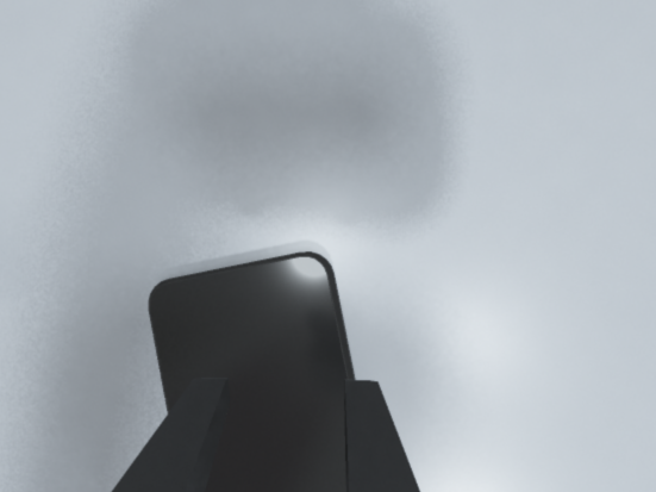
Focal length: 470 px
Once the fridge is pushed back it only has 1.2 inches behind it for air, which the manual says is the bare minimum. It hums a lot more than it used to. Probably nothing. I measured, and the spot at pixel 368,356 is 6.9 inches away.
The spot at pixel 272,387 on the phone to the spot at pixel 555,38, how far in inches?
6.3

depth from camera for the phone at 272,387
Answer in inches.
6.8

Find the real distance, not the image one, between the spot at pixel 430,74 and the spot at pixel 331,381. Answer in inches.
4.6

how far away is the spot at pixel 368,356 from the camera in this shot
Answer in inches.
6.9

